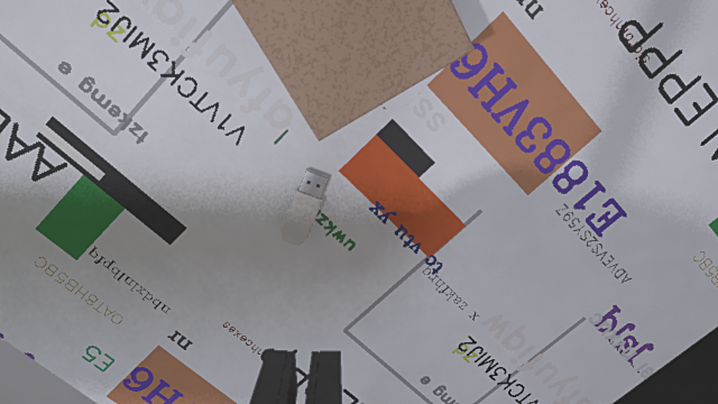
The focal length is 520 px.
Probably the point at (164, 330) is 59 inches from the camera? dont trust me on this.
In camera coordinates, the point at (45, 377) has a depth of 46.7 inches.
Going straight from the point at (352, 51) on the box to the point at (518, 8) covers 3.8 inches.
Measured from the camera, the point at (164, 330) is 11.9 inches away.
